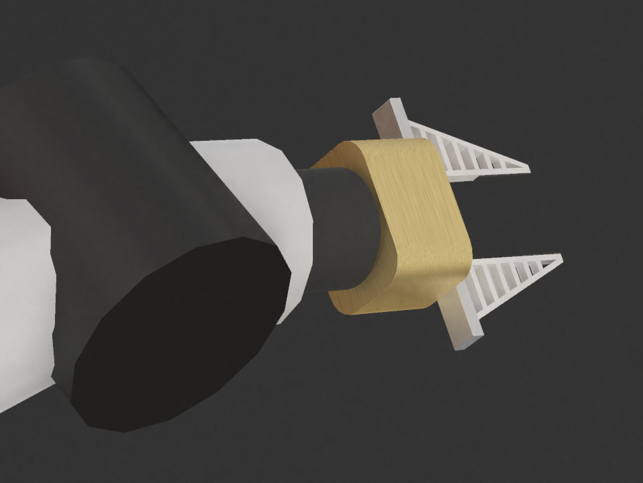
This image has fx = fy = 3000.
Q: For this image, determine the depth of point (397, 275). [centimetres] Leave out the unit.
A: 118.9
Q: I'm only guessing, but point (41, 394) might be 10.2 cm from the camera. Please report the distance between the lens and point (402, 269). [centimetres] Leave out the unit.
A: 118.9
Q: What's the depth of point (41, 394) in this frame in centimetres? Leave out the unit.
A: 225.7
